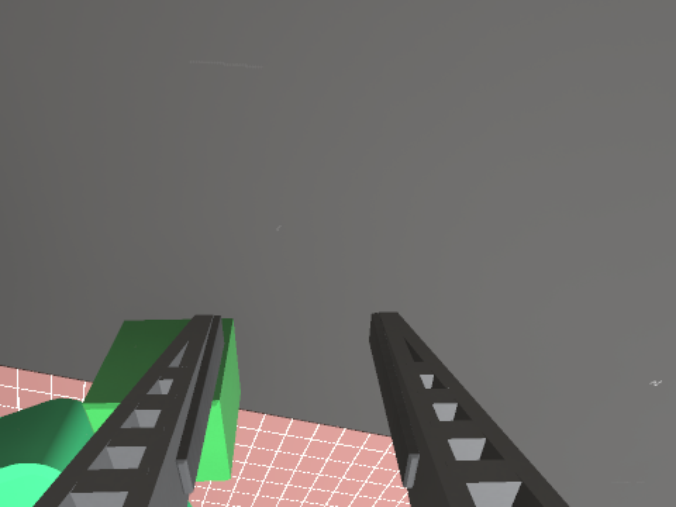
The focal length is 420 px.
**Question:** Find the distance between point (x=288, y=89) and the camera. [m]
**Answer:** Approximately 0.116 metres.

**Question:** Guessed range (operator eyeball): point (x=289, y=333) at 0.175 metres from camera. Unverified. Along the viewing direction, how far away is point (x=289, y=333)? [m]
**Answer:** The depth is 0.161 metres.

